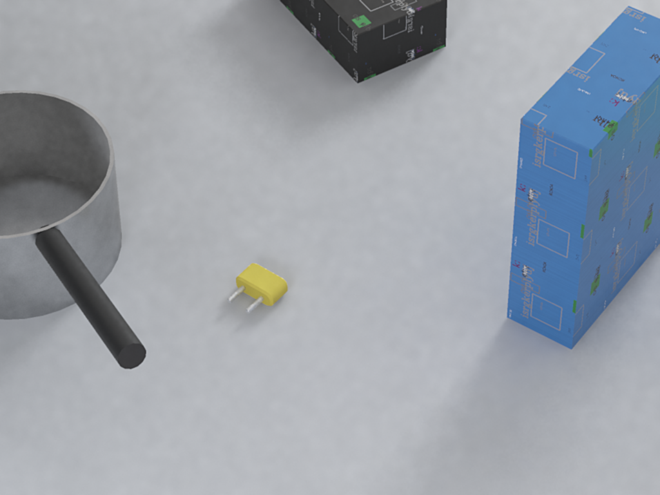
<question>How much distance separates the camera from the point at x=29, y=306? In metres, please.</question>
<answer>1.58 m</answer>
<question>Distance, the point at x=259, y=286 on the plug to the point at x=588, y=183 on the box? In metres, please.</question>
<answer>0.3 m</answer>
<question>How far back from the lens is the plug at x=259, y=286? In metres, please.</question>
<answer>1.59 m</answer>
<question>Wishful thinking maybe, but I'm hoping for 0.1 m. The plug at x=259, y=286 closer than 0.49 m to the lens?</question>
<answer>No</answer>
